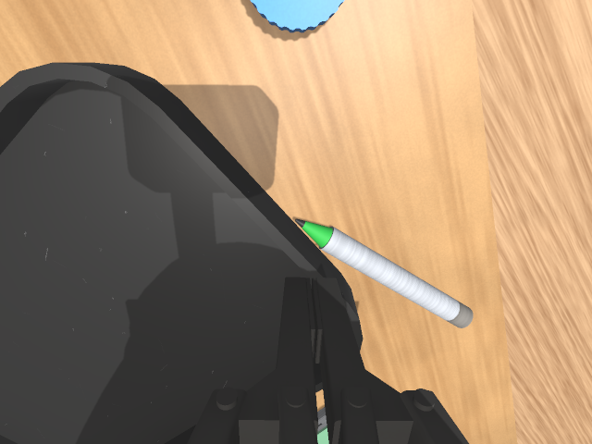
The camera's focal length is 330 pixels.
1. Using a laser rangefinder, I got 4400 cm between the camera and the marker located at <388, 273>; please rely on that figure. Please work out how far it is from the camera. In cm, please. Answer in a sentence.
Roughly 14.5 cm. The 4400 cm figure must have the wrong number or unit.
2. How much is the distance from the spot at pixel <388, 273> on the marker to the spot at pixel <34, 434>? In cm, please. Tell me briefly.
Somewhere around 23.5 cm.
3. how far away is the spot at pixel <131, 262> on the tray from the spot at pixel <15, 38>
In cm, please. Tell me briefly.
Roughly 9.2 cm in a straight line.
